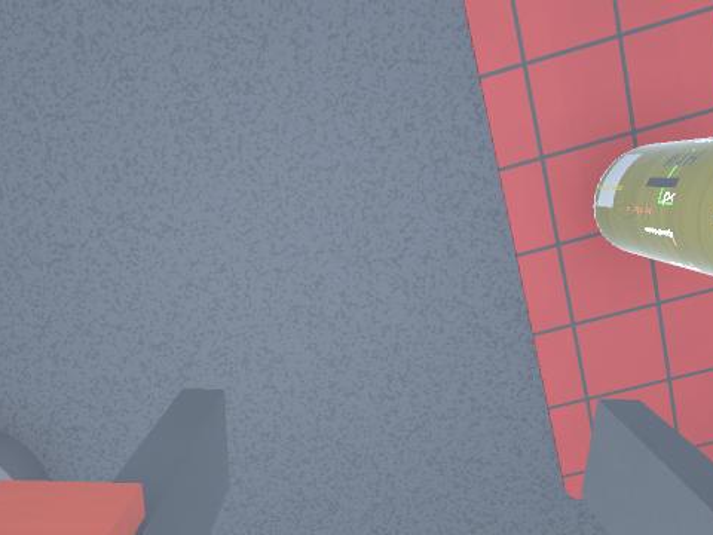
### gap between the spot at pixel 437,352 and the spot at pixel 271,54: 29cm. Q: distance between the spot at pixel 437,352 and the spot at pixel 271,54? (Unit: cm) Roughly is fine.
29

